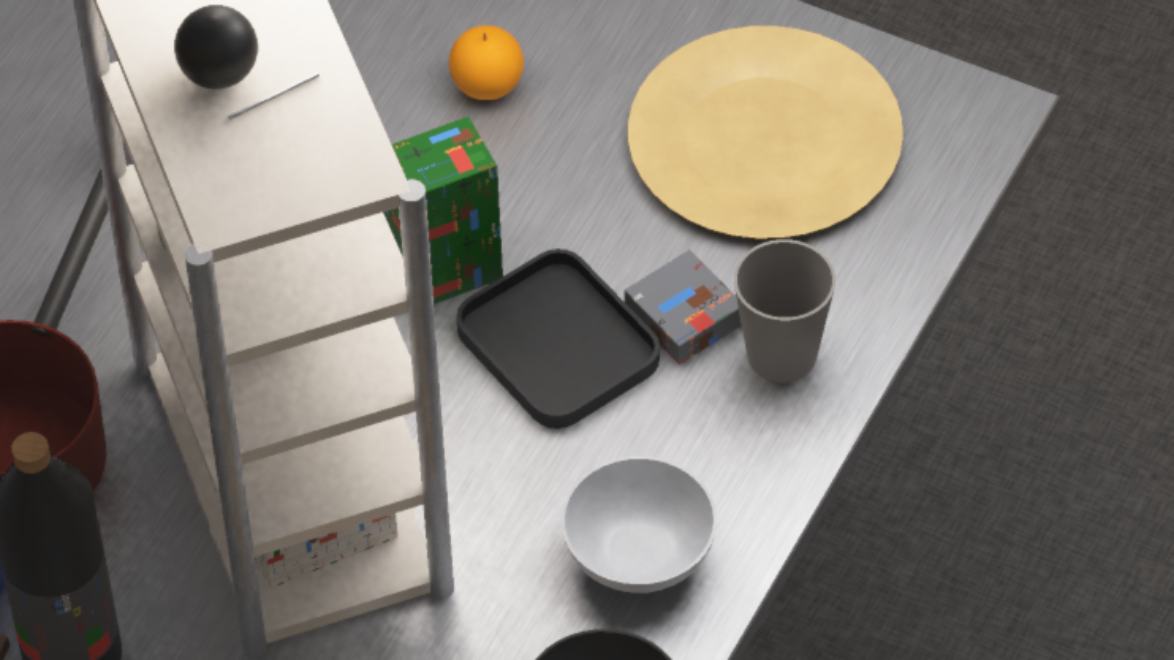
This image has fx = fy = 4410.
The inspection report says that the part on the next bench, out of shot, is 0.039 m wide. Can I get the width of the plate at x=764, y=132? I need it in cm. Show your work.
Depth: about 414.6 cm
Endpoints: (628, 131), (901, 131)
Span in pixels = 901 - 628 = 273 px
Actual span = depth * span in pixels / focal length = 414.6 * 273 / 4410 = 25.7 cm
